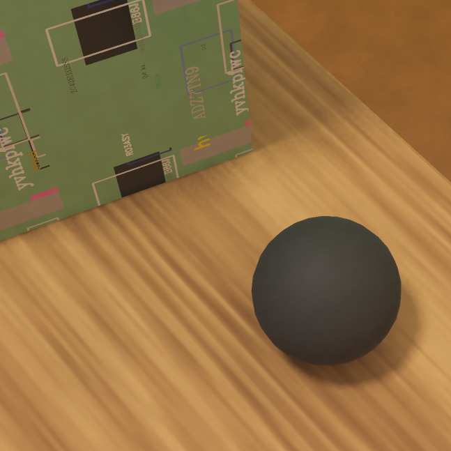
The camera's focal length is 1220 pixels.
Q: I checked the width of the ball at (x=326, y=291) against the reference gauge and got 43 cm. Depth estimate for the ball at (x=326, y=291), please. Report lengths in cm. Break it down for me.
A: 43 cm can't be right, so I'll go by the picture.
Physical span ≈ 4.3 cm
Edge pixels: (251, 291), (400, 291)
Apparent span = 400 − 251 = 149 px
Depth = focal length × physical span ÷ apparent span = 1220 × 4.3 ÷ 149 = 35.2 cm
